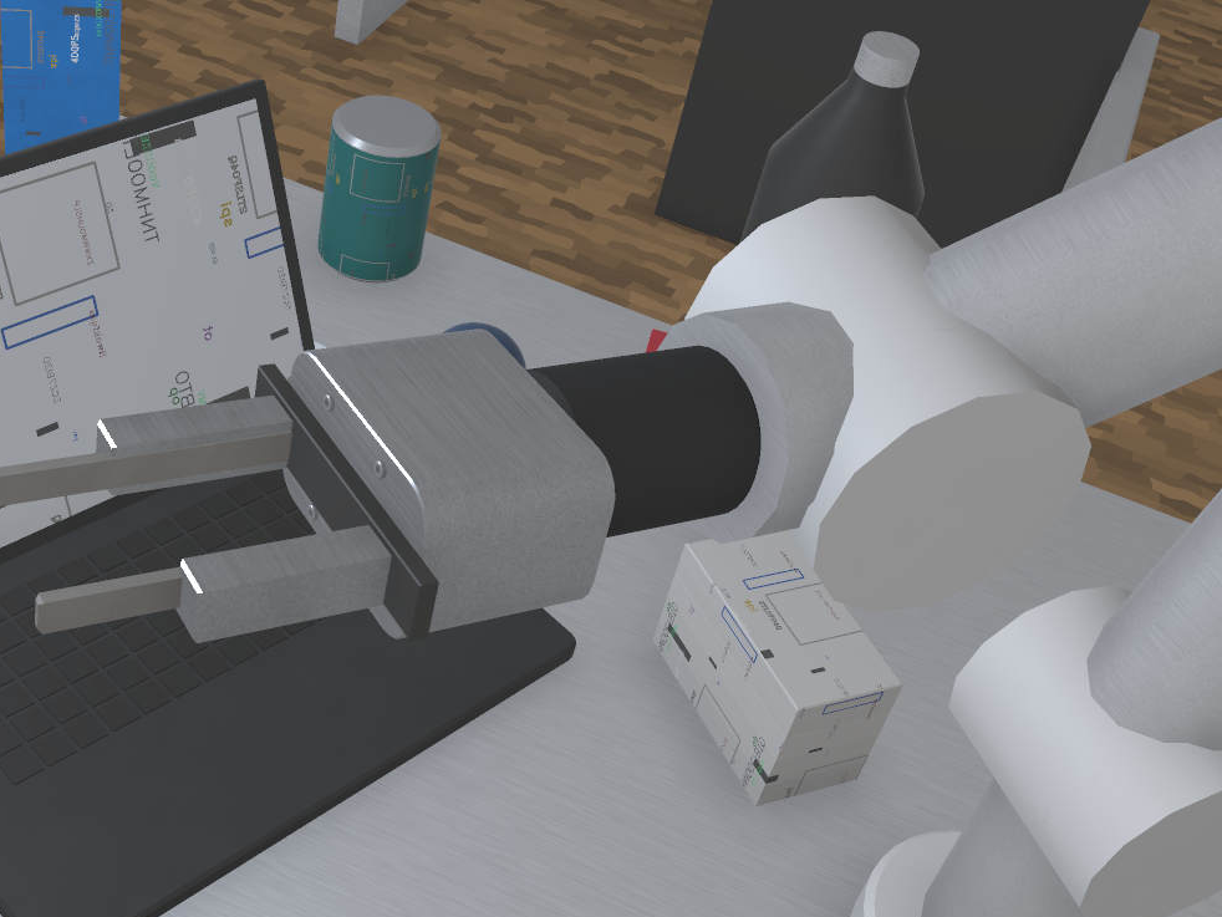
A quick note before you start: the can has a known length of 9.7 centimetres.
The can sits 87.3 centimetres from the camera.
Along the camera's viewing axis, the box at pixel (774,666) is 66.6 centimetres out.
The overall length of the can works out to 9.7 centimetres.
